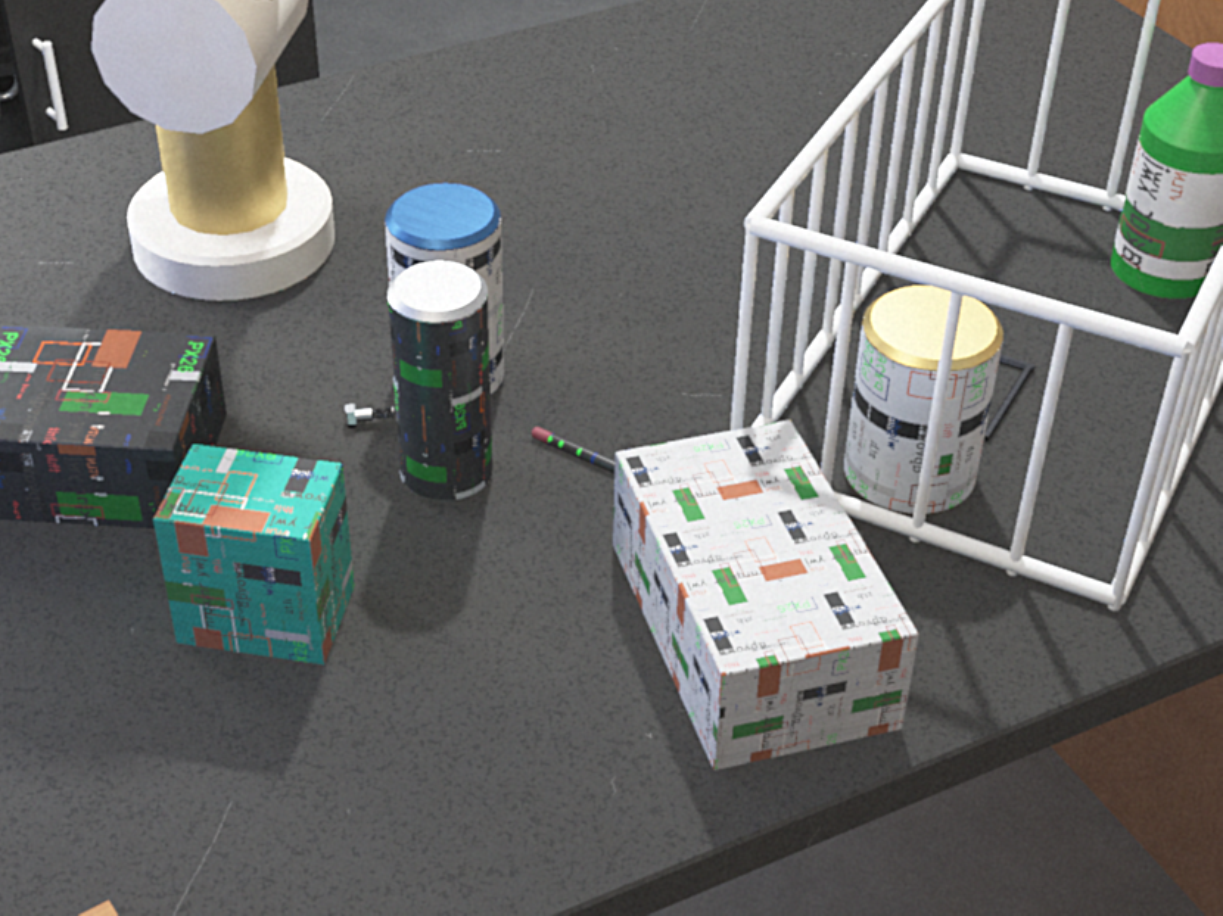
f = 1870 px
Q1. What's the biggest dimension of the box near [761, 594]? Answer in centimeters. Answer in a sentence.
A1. I'd put the box near [761, 594] at 17.8 centimeters.

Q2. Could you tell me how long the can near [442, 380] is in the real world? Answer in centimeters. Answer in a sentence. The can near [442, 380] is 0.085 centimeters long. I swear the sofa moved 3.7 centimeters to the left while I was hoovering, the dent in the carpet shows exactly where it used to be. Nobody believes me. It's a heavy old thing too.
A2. About 13.9 centimeters, going by the photo. Is 0.085 centimeters a typo?

